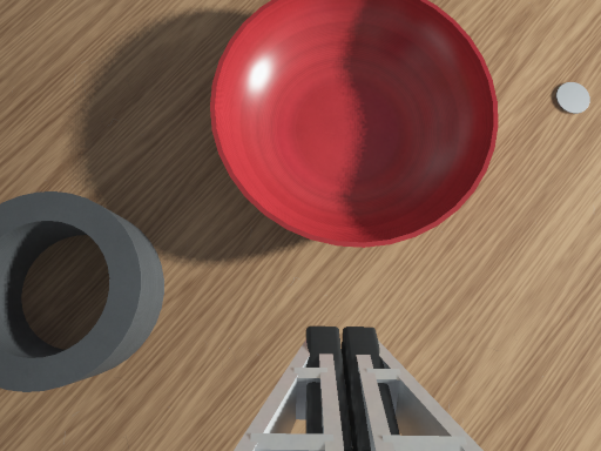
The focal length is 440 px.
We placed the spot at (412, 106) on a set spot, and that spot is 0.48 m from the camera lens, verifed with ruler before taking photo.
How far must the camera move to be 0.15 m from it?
0.33 m
